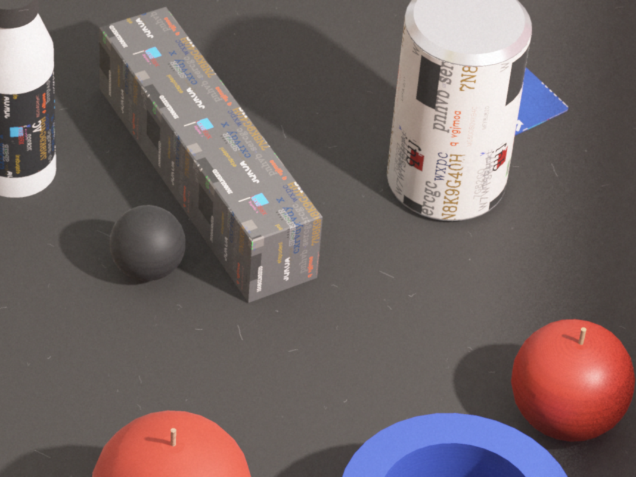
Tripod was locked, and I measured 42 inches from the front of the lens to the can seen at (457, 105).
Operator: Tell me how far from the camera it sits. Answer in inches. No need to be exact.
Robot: 42 inches
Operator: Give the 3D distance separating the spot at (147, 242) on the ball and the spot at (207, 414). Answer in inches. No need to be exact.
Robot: ~3 inches
